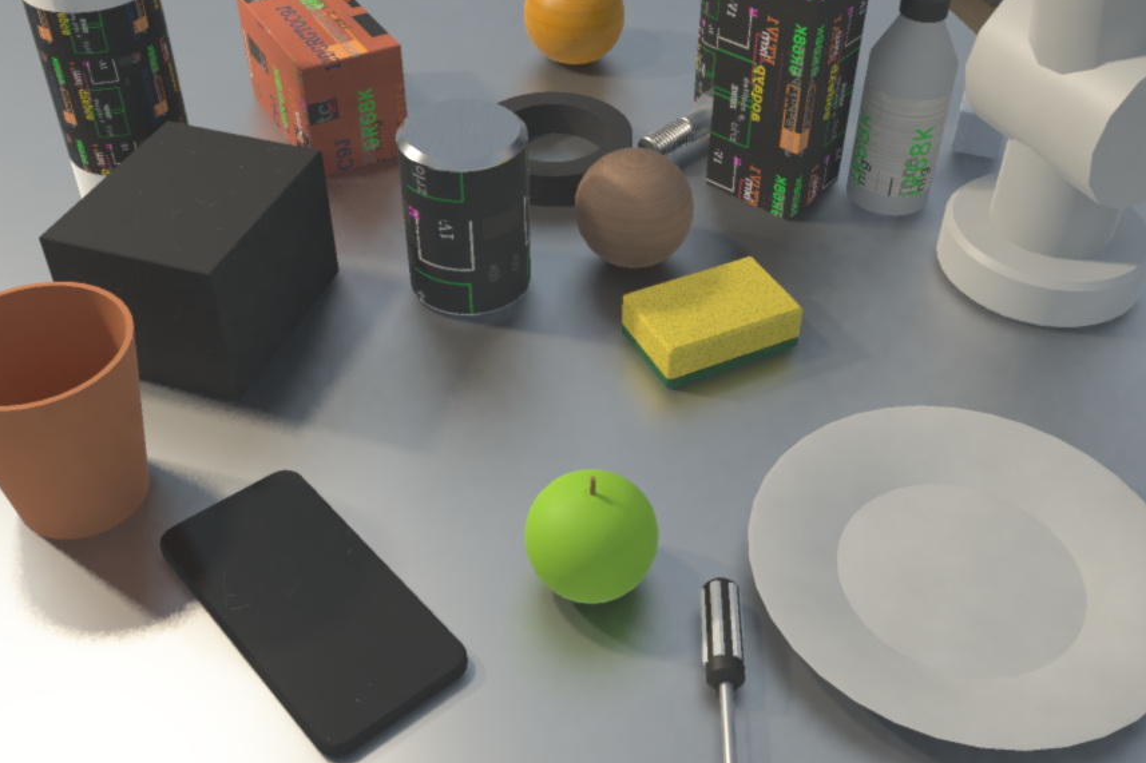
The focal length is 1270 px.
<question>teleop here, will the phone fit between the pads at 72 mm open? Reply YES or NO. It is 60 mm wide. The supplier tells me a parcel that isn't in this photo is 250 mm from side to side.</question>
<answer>YES</answer>
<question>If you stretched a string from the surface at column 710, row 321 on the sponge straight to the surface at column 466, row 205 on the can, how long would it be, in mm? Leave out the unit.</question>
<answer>119</answer>
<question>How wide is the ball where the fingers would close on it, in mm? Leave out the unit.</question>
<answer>55</answer>
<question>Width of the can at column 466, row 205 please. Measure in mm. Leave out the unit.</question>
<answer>56</answer>
